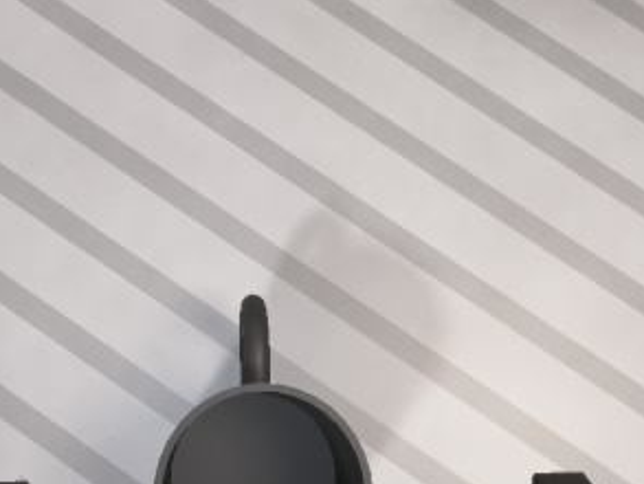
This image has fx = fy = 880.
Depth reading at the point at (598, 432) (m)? 0.415m
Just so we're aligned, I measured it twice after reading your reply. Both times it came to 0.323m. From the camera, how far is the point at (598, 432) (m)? 0.323m
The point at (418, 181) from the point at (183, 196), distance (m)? 0.087m
